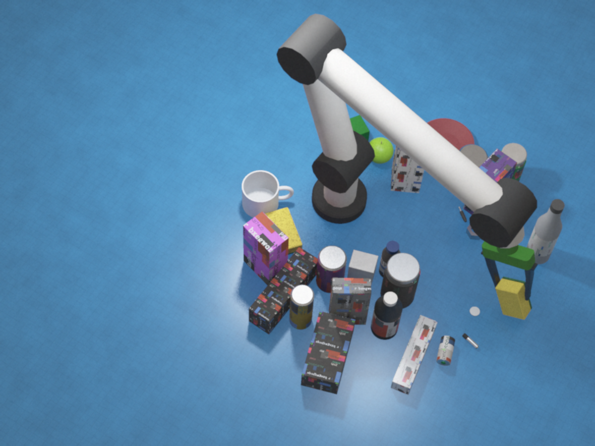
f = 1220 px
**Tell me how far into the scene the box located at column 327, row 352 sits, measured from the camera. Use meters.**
Around 2.73 metres.

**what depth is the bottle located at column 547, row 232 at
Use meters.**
Around 2.81 metres.

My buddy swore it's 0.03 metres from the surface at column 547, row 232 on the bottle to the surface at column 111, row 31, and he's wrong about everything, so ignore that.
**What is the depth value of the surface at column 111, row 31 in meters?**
Around 3.25 metres.

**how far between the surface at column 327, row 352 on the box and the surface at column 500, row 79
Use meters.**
Around 0.94 metres.

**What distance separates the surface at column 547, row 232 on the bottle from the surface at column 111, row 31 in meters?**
Around 1.27 metres.

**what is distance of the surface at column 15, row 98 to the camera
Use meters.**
Around 3.13 metres.

